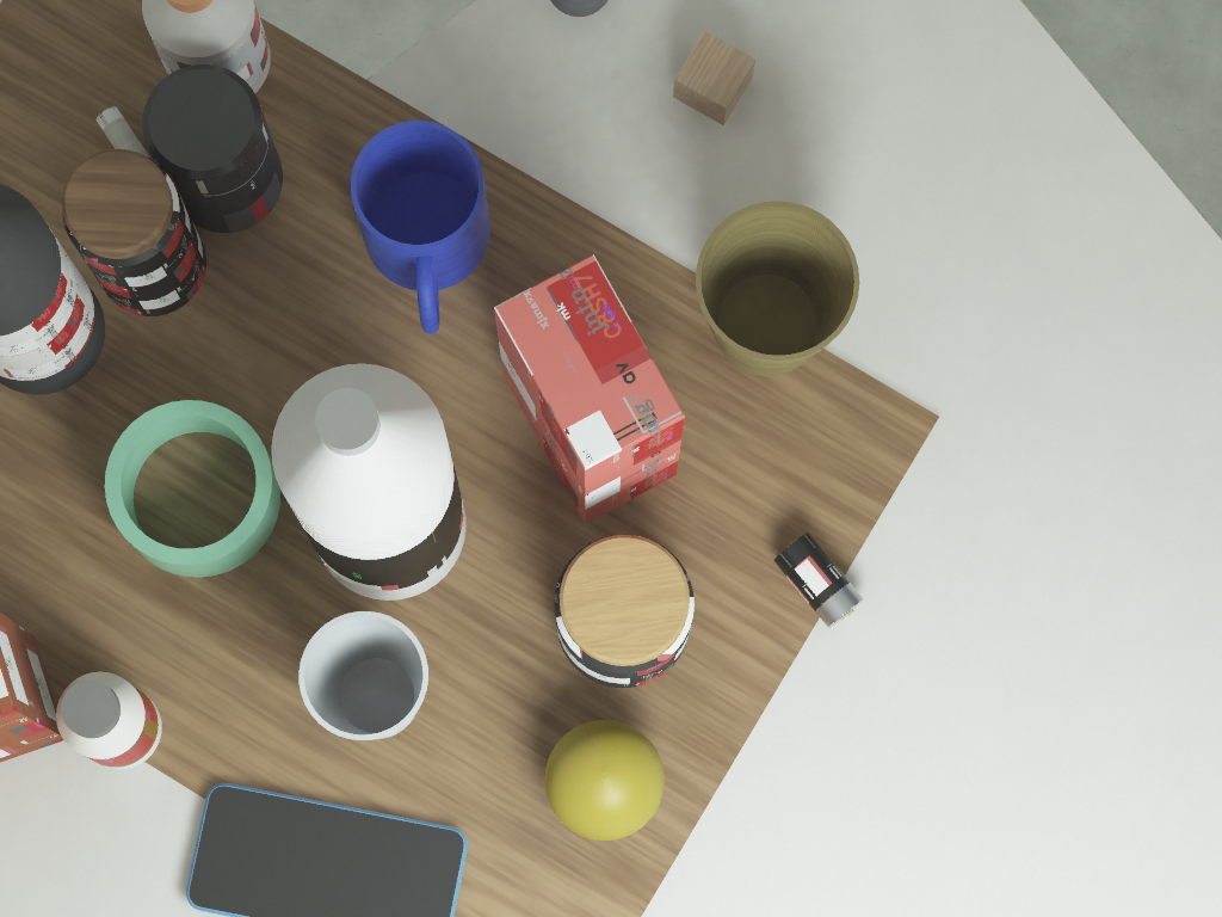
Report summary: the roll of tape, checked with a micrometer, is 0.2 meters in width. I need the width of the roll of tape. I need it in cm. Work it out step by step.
Real size = 20.0 cm, as given
Answer: 20.0 cm
